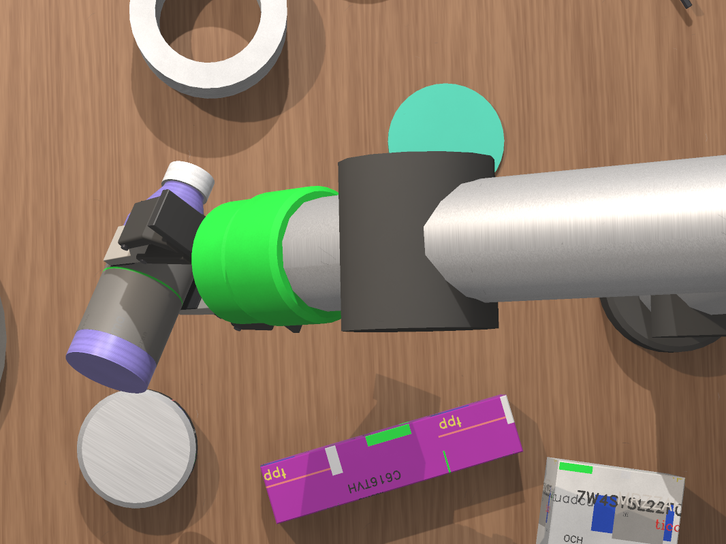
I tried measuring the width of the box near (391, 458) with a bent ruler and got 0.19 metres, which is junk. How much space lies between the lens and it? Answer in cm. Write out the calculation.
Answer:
Physical size ≈ 4.3 cm
Edges: (382, 429), (399, 487)
Size in the image = √((399 − 382)² + (487 − 429)²) = 60 px
Focal length ≈ 1820 px
Depth = focal length × physical size ÷ size in the image = 1820 × 4.3 ÷ 60 = 130.4 cm
